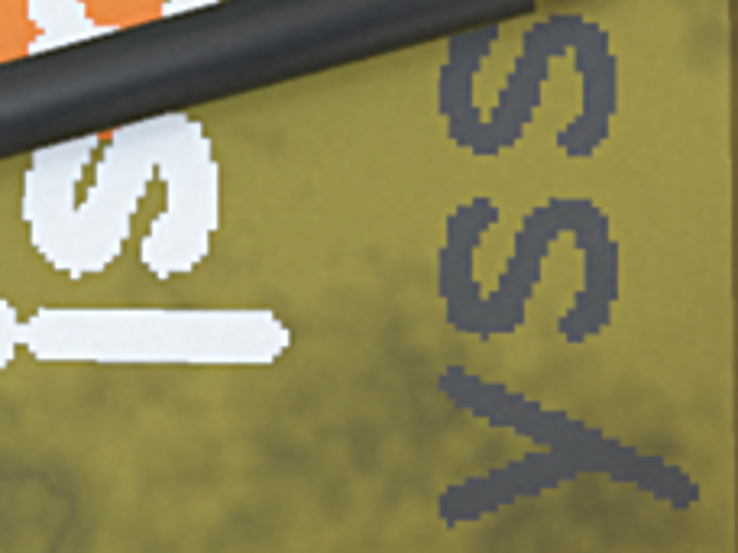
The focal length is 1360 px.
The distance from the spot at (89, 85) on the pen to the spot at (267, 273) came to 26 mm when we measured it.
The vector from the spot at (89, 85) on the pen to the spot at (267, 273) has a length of 26 mm.
